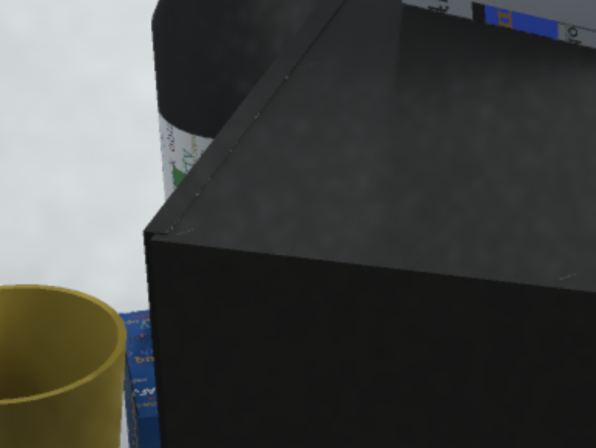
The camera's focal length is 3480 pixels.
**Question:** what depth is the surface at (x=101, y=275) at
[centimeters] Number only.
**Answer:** 158.8

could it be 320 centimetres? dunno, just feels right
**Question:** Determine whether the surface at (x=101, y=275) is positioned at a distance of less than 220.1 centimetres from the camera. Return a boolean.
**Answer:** true

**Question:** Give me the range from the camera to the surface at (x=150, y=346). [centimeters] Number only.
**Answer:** 138.3

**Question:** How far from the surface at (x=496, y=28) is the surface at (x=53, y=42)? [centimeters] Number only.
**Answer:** 75.3

